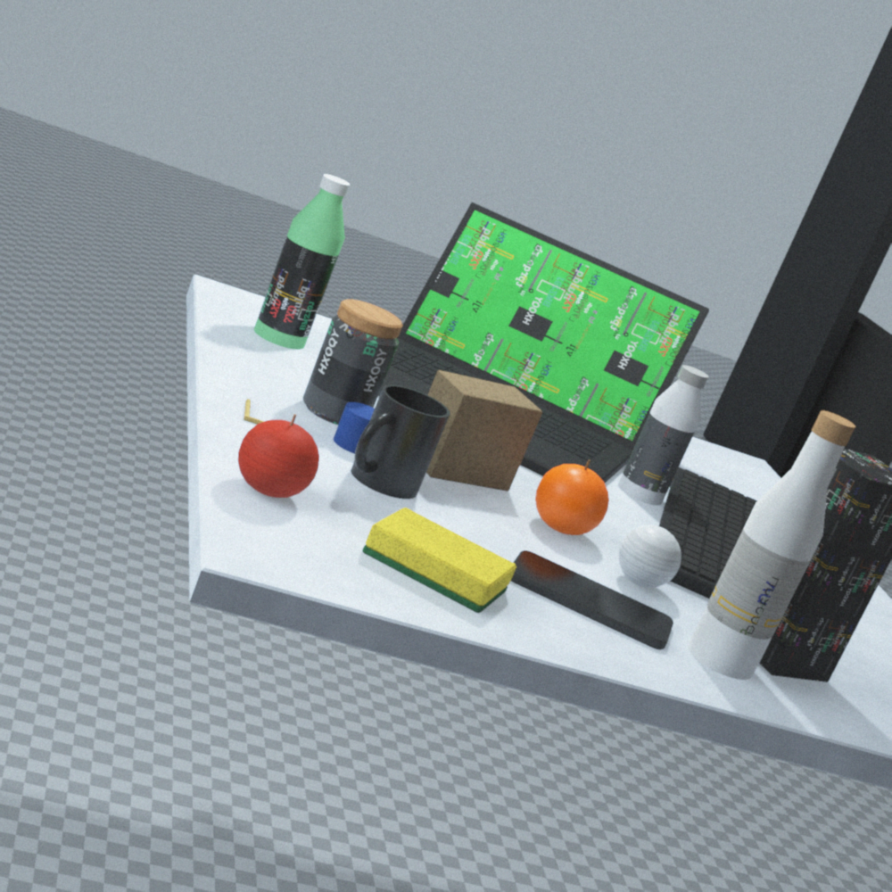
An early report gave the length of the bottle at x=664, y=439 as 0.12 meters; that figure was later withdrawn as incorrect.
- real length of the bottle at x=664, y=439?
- 0.15 meters
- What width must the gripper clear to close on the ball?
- 0.06 meters
